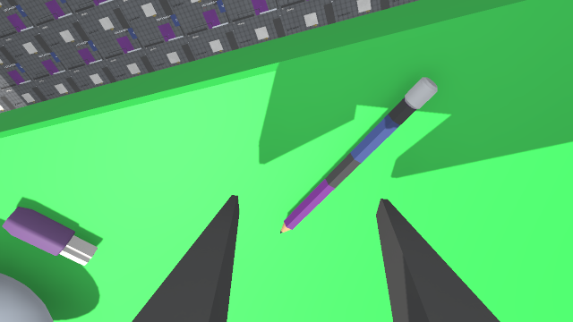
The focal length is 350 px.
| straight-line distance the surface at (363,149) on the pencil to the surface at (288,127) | 1.2 inches |
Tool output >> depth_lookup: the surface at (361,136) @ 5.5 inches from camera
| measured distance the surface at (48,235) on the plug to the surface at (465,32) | 8.5 inches |
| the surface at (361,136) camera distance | 5.5 inches |
